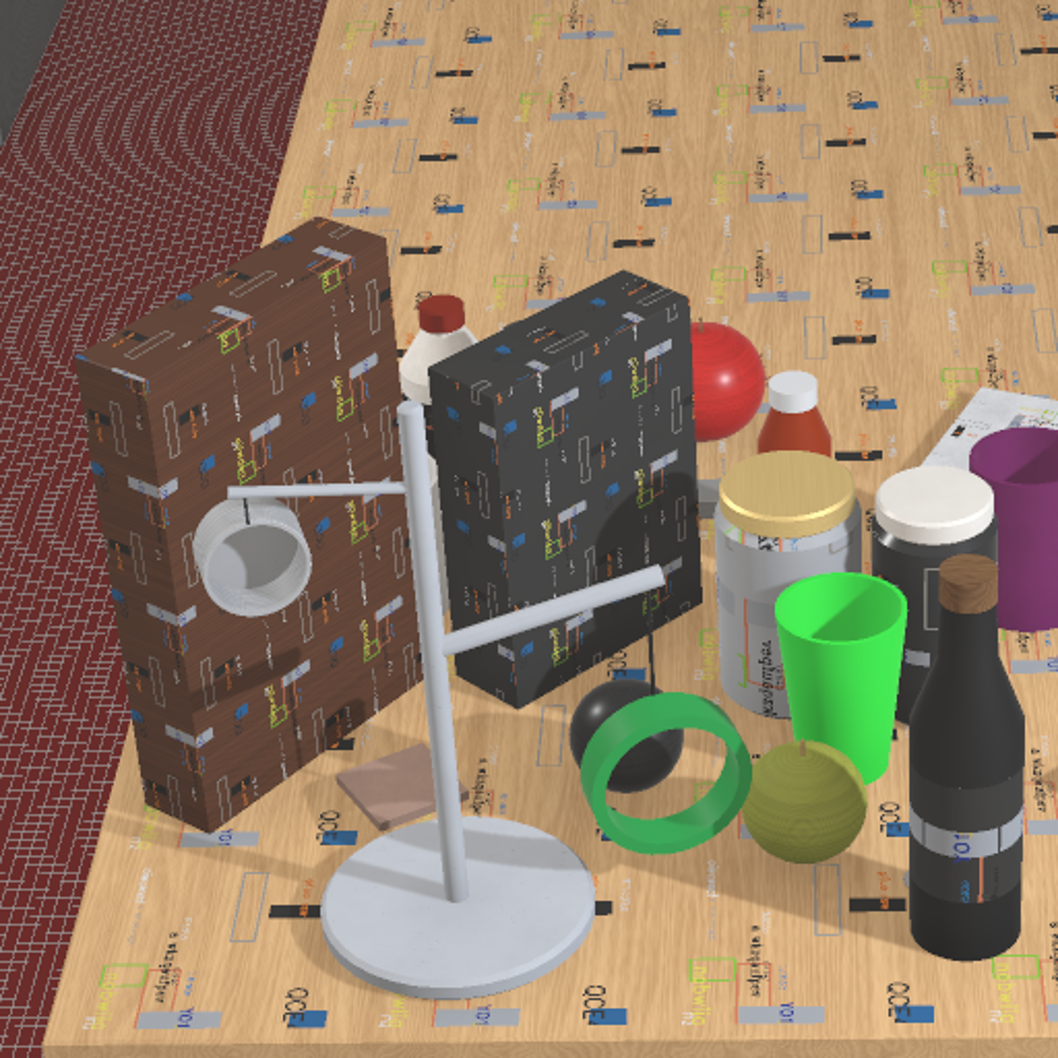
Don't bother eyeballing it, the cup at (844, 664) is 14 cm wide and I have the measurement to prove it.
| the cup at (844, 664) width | 14 cm |
